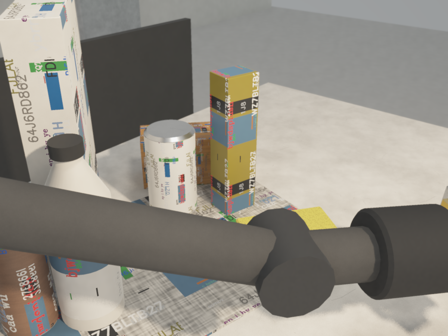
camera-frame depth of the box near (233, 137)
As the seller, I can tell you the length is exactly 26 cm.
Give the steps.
Actual size ≈ 26.0 cm (as stated)
Edges: (234, 66), (236, 211)
Size in the image = √((236 − 234)² + (211 − 66)²) = 145 px
Focal length ≈ 480 px
Depth = focal length × actual size / size in the image = 480 × 26.0 / 145 = 86.1 cm
